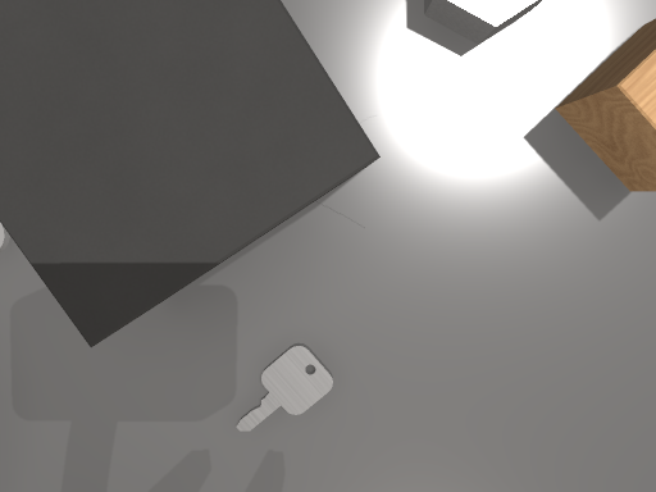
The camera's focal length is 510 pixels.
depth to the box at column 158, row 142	13.1cm.
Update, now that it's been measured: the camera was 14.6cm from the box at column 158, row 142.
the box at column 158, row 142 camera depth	14.6cm.
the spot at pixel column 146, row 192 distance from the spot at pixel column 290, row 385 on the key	10.8cm.
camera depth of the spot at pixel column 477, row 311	21.5cm.
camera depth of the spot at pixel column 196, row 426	22.3cm.
